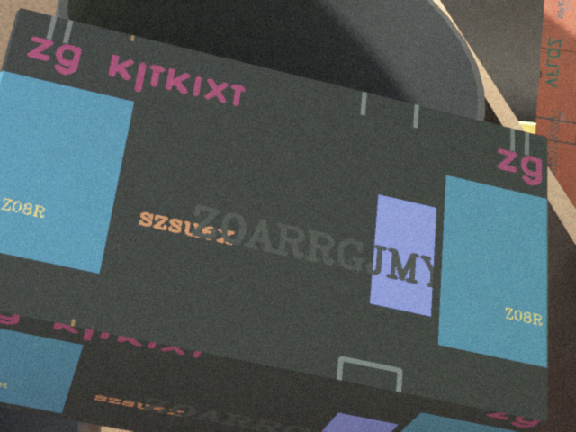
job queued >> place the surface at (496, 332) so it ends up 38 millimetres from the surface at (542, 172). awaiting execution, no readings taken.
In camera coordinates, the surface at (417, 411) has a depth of 323 millimetres.
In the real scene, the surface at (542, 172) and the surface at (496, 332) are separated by 55 millimetres, point to point.
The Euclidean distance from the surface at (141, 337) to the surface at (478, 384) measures 87 millimetres.
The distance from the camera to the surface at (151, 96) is 335 millimetres.
